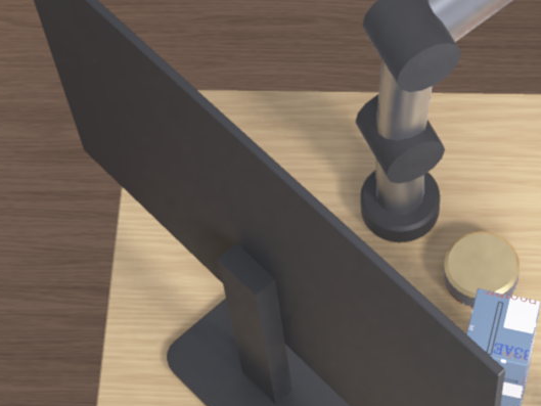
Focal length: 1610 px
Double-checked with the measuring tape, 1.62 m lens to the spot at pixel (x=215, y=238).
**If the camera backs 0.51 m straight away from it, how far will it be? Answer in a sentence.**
Going by the figure you gave, it's 2.13 m.

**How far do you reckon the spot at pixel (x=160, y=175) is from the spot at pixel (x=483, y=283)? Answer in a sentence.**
The 3D distance between the spot at pixel (x=160, y=175) and the spot at pixel (x=483, y=283) comes to 0.4 m.

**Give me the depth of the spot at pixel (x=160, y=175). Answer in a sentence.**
The camera sees the spot at pixel (x=160, y=175) at a depth of 1.63 m.

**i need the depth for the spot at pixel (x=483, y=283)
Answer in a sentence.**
The distance between the lens and the spot at pixel (x=483, y=283) is 1.79 m.

